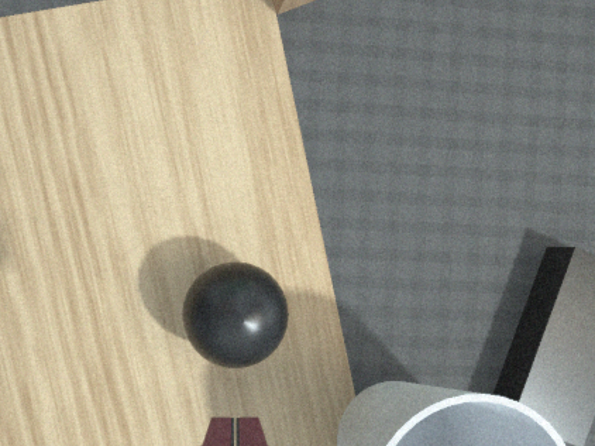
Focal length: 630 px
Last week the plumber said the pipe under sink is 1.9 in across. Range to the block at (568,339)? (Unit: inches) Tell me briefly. 13.7 in from the camera.
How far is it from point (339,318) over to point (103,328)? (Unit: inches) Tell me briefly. The distance is about 5 in.
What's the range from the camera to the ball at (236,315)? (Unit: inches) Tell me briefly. Estimated at 11.2 in.
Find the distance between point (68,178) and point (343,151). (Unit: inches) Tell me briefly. Roughly 5.9 in in a straight line.
